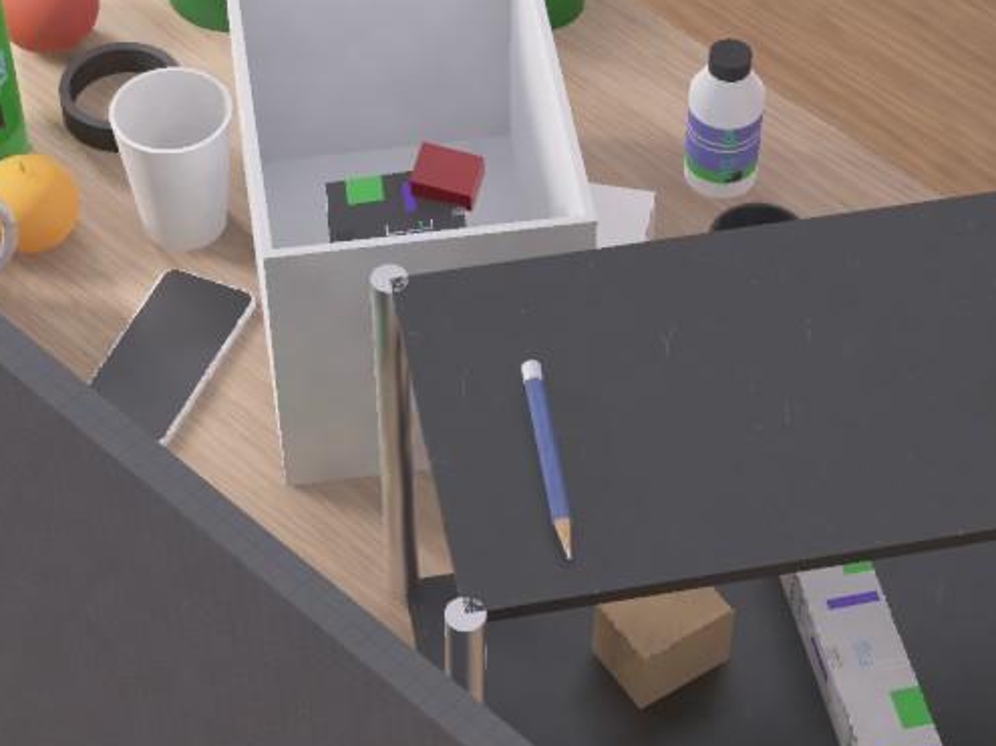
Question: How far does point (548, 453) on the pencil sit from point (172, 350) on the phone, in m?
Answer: 0.5

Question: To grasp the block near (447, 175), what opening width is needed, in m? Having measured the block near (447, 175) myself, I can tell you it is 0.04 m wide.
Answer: 0.04

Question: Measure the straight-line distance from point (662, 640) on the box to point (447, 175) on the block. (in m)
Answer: 0.31

